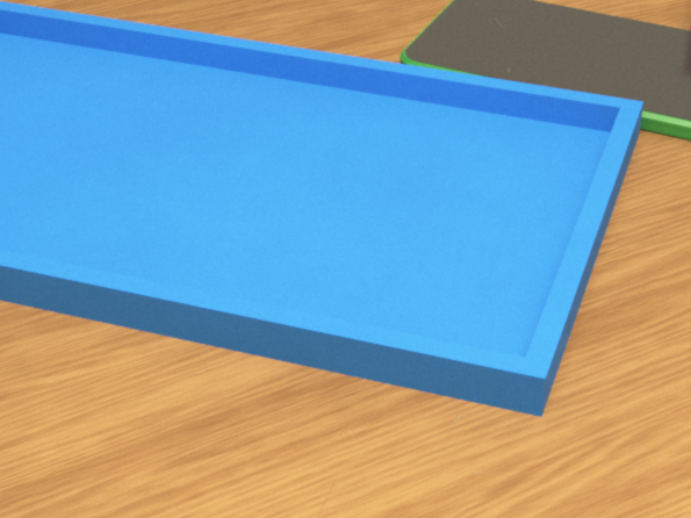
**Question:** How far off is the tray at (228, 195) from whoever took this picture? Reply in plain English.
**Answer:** Approximately 0.494 metres.

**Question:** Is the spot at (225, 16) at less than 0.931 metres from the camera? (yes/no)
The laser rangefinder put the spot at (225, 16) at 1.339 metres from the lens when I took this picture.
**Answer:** No.

